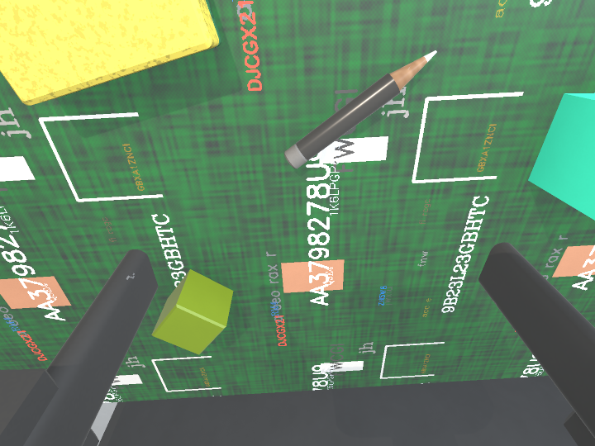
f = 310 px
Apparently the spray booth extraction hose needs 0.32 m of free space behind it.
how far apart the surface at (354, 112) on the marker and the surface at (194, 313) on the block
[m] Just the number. 0.15
